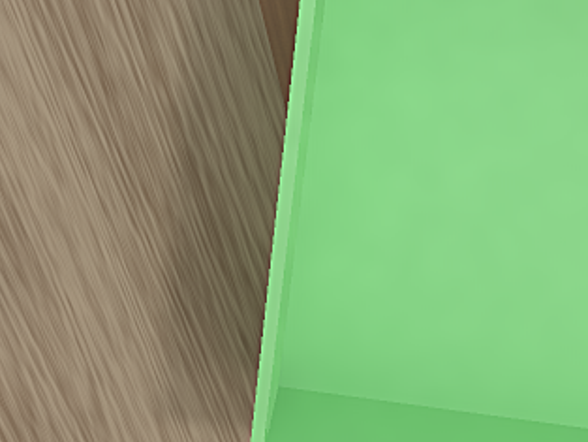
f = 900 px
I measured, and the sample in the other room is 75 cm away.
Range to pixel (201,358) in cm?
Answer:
Maybe 37.5cm.
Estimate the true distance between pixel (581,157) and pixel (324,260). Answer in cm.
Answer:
Around 10.5cm.
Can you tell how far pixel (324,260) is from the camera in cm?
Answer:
35.5cm.
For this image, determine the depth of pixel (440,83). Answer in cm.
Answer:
Its depth is about 33.1cm.
